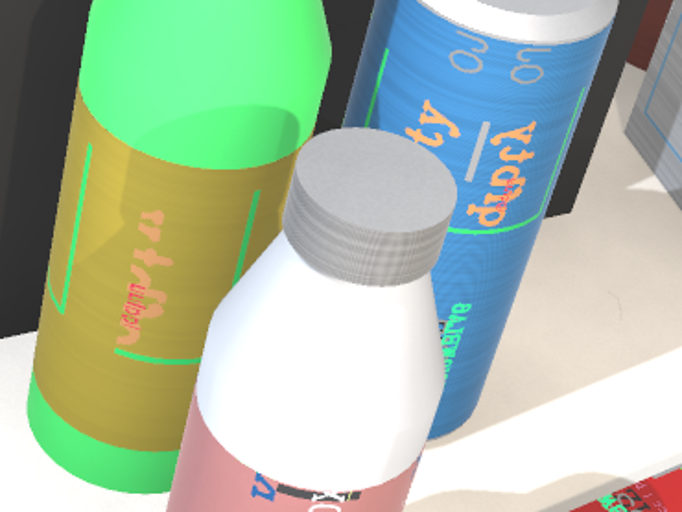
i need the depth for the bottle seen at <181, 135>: 42.6 cm
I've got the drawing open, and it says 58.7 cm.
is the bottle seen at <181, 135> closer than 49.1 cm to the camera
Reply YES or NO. NO
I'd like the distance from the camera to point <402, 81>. 63.3 cm
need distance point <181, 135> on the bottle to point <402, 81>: 8.2 cm
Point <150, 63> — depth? 57.9 cm
